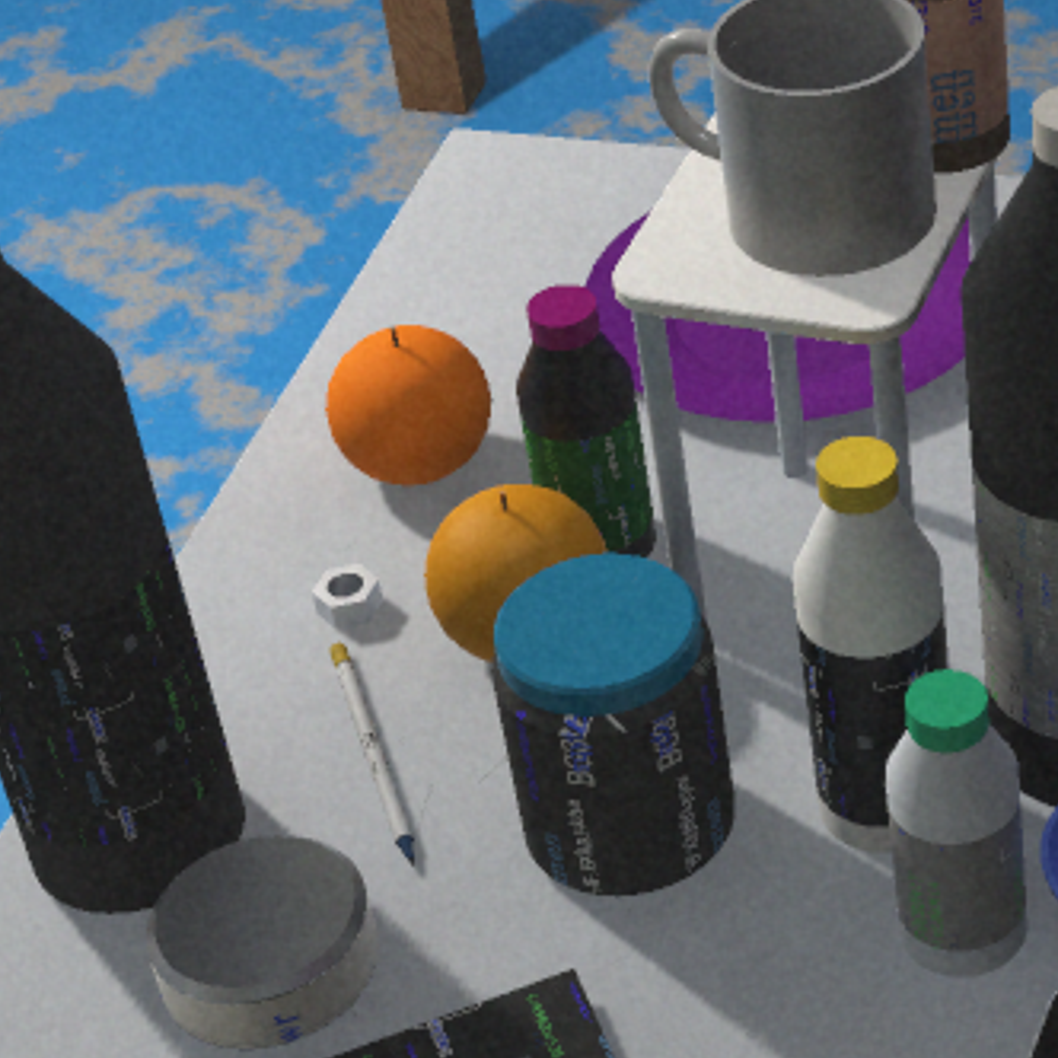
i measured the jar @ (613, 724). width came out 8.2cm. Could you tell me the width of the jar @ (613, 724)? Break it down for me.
True size ~ 8.2 cm (given)
There's nothing to calculate: the width is 8.2 cm.
